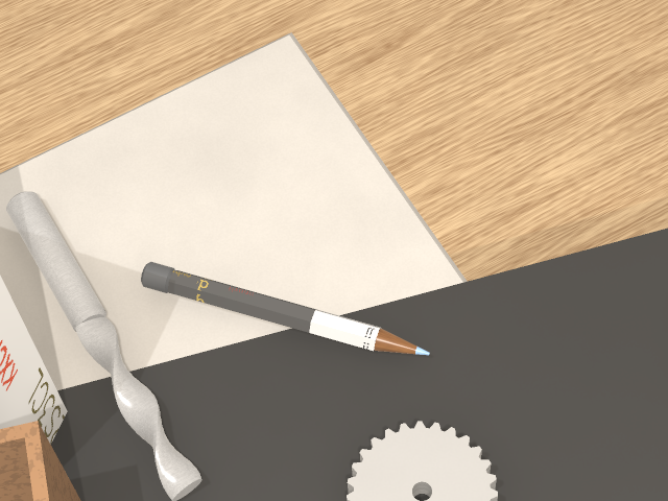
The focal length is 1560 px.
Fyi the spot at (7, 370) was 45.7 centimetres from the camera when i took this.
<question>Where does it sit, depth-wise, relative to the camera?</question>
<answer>45.7 centimetres</answer>
